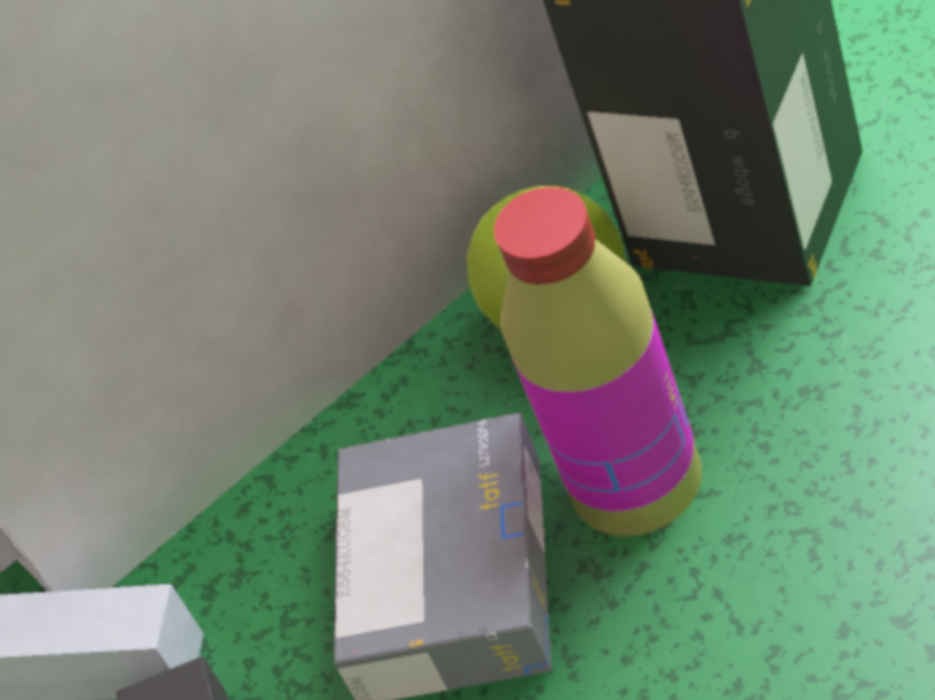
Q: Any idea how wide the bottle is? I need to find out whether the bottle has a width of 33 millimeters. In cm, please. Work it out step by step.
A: Distance from the camera ≈ 75.5 cm
Endpoints: (522, 383), (658, 338)
Apparent size = √((658 − 522)² + (383 − 338)²) = 143 px
Focal length ≈ 2290 px
Real size = distance from the camera × apparent size ÷ focal length = 75.5 × 143 ÷ 2290 = 4.7 cm
